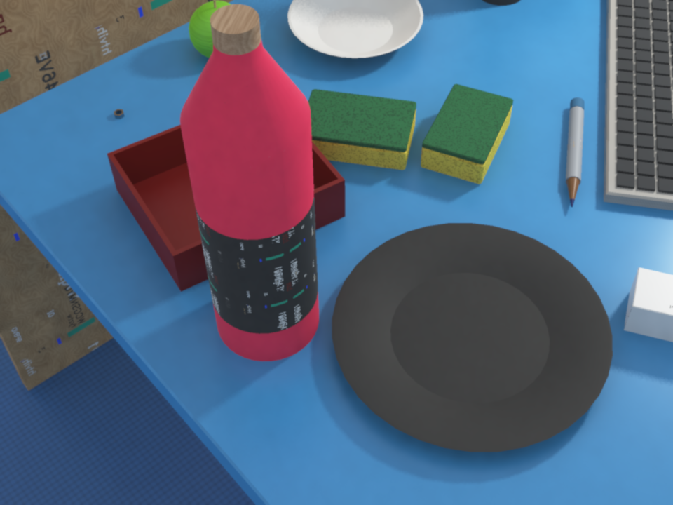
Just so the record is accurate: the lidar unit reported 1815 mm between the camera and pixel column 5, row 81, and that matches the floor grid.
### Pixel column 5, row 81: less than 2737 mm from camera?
Yes.

